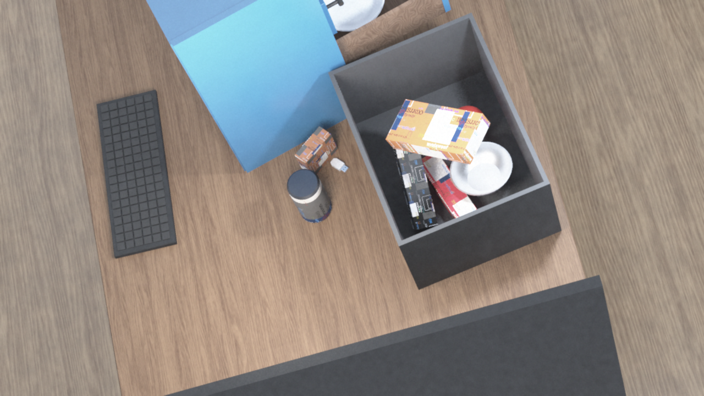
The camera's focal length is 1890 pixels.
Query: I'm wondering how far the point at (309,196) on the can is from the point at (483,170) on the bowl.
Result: Around 1.1 ft.
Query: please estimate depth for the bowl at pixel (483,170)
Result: Around 12.2 ft.
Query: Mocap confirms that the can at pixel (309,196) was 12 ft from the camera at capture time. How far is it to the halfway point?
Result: 6 ft.
